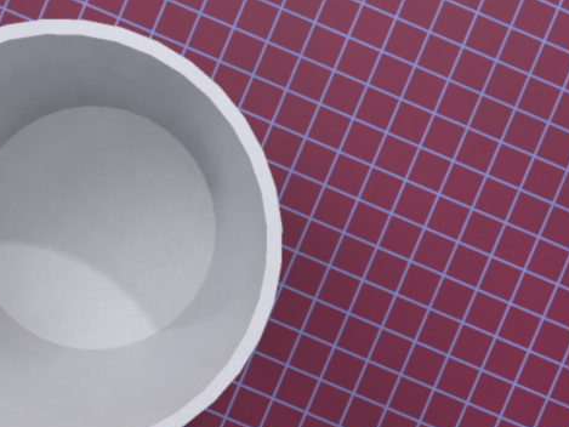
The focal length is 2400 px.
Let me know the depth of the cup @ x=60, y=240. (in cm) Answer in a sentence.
The distance between the lens and the cup @ x=60, y=240 is 56 centimeters.

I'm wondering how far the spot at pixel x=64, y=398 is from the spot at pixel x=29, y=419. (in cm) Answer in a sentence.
Taking depth into account, the spot at pixel x=29, y=419 and the spot at pixel x=64, y=398 are 1.9 centimeters apart.

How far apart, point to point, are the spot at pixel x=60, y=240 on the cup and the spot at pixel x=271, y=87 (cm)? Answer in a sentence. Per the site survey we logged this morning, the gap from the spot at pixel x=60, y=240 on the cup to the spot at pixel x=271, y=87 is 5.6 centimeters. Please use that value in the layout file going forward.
The direct distance between the spot at pixel x=60, y=240 on the cup and the spot at pixel x=271, y=87 works out to 5.6 centimeters.

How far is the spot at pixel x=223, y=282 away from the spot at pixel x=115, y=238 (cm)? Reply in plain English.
Straight-line distance, the spot at pixel x=223, y=282 to the spot at pixel x=115, y=238: 3.5 centimeters.

